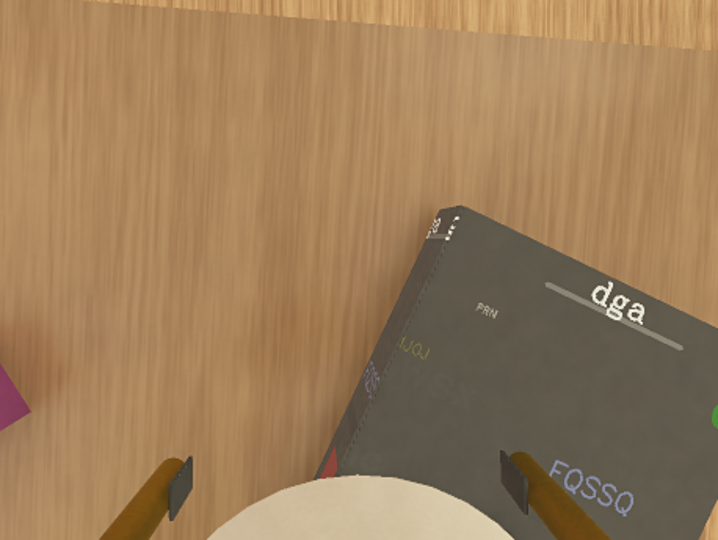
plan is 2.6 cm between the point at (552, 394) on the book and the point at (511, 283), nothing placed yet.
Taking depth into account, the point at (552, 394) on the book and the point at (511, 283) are 4.4 cm apart.
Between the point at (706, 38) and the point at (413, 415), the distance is 20.5 cm.
